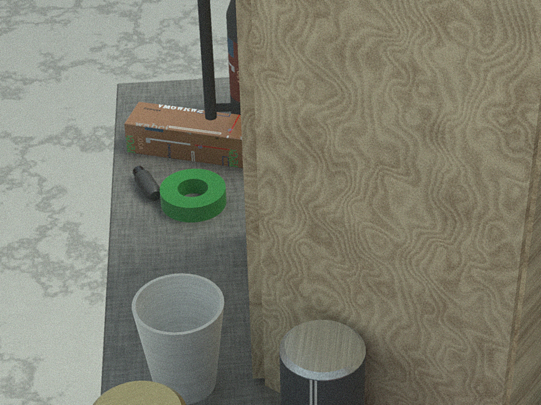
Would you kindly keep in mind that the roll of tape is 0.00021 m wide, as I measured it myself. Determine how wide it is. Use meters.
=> That 0.00021 m doesn't fit this picture. I'd estimate 0.067 m.
